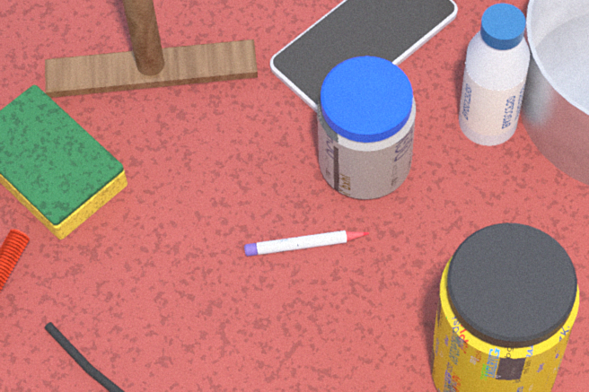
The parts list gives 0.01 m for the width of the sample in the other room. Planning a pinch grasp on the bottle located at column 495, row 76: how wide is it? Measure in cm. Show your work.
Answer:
Depth ≈ 107.9 cm
Edge pixels: (464, 70), (526, 78)
Size in the image = sqrt((526 - 464)^2 + (78 - 70)^2) = 63 px
Focal length ≈ 1530 px
Real size = depth * size in the image / focal length = 107.9 * 63 / 1530 = 4.4 cm
